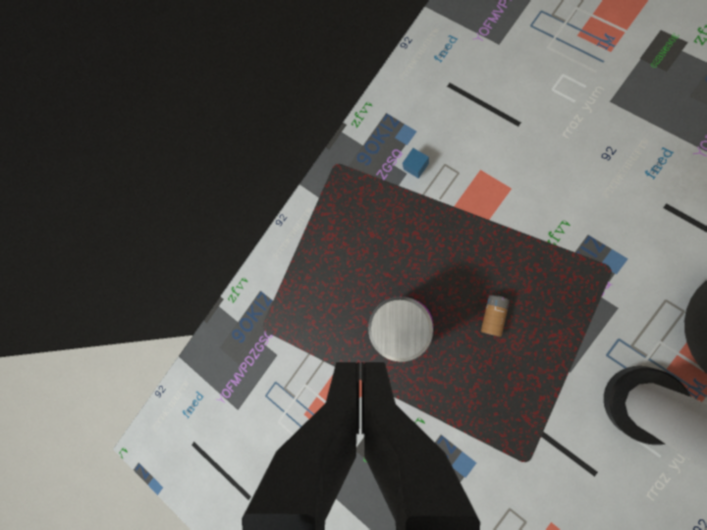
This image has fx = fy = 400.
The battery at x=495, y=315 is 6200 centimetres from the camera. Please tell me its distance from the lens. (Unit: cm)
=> Roughly 51.3 centimetres. The 6200 centimetres figure must have the wrong number or unit.
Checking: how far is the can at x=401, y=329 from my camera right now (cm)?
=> 45.2 centimetres.
